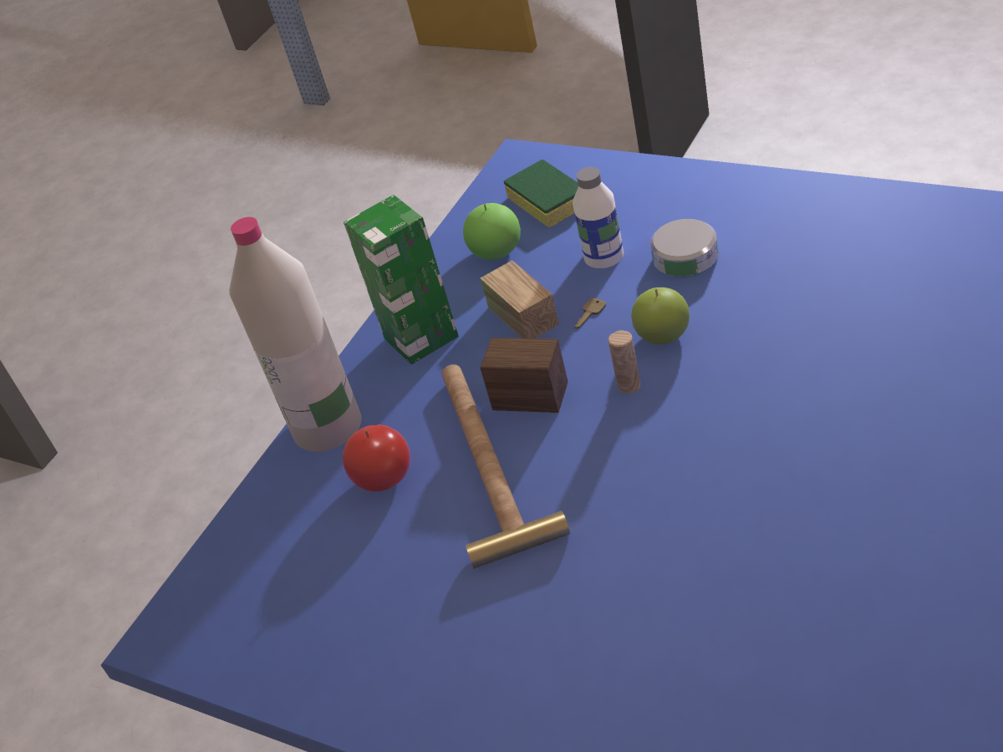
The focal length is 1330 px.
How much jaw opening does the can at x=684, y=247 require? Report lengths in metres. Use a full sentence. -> The width across the can at x=684, y=247 works out to 0.08 metres.
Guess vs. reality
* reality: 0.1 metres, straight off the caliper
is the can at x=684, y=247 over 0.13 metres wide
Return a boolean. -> False
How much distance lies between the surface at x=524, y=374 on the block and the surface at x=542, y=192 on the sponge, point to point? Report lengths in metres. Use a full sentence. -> The surface at x=524, y=374 on the block and the surface at x=542, y=192 on the sponge are 0.49 metres apart.
